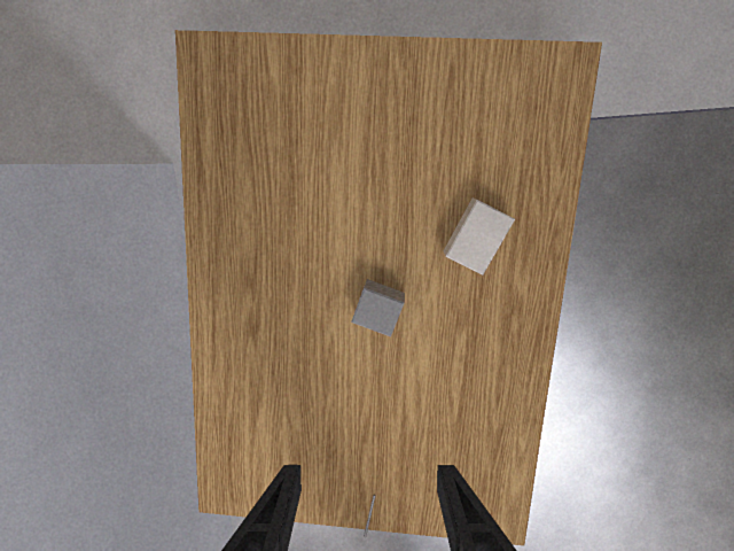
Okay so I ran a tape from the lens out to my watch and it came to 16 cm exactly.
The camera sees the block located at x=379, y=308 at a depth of 40.9 cm.
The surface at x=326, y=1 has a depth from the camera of 96.9 cm.
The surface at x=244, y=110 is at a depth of 41.1 cm.
